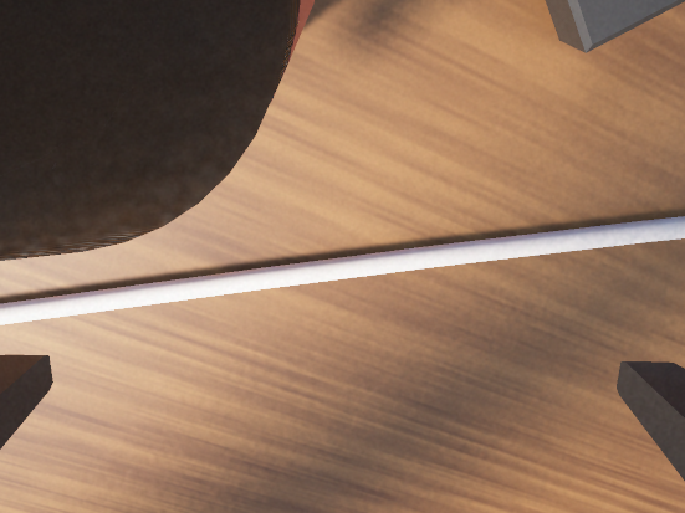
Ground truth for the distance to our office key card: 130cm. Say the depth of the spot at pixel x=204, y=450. 19.7cm
